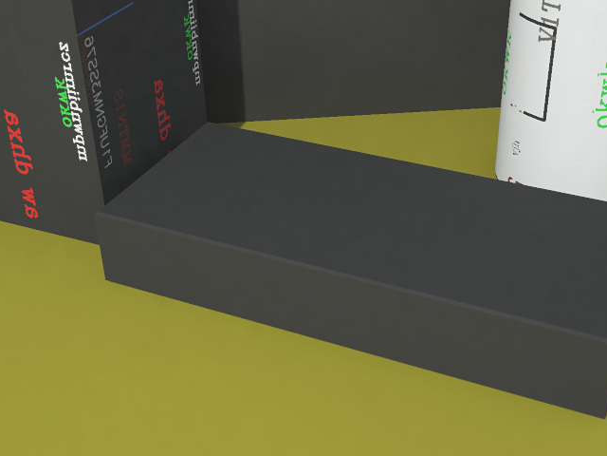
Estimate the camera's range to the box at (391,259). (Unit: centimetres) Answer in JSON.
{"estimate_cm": 25.8}
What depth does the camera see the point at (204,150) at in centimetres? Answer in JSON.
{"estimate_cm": 31.4}
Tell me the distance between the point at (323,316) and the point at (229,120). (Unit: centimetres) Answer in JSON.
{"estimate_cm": 14.5}
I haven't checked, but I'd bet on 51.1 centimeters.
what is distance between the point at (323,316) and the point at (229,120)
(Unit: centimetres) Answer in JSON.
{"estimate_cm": 14.5}
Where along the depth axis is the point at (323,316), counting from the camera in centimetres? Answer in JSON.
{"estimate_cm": 26.4}
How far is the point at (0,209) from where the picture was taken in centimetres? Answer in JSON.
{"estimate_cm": 32.4}
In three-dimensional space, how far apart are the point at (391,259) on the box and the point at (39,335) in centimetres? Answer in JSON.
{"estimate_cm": 10.3}
